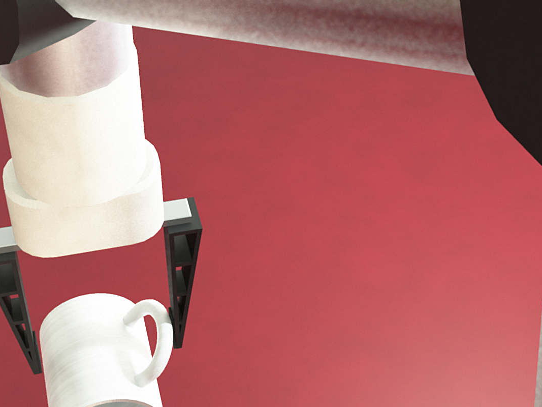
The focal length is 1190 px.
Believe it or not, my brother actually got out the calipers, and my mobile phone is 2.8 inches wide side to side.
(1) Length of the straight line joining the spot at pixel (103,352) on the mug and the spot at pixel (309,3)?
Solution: 16.8 inches
